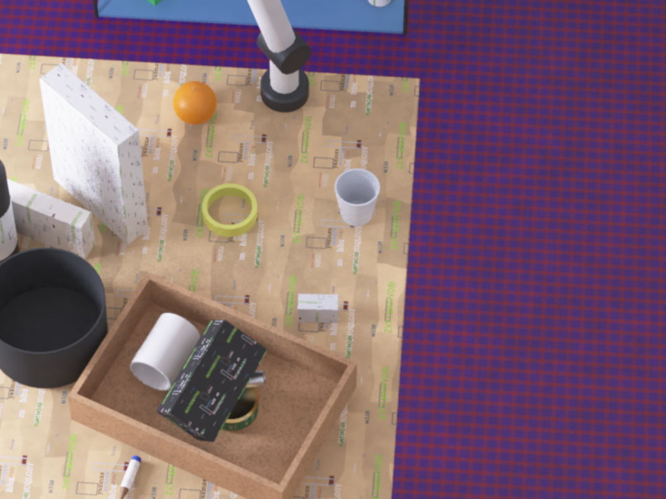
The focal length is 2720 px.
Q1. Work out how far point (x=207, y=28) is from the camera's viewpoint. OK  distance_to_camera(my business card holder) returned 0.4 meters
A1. Approx. 5.7 meters

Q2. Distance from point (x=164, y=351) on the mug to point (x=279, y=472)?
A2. Approx. 0.3 meters

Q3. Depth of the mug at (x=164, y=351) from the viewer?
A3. Approx. 4.3 meters

